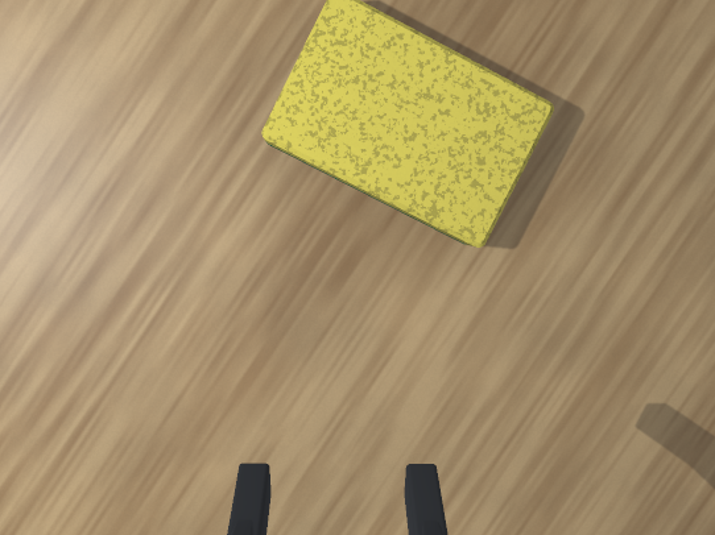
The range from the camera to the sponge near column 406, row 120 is 27.8 centimeters.
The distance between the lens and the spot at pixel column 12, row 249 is 29.4 centimeters.
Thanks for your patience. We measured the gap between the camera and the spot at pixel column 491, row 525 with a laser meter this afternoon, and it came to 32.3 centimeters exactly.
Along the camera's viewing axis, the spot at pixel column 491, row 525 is 32.3 centimeters out.
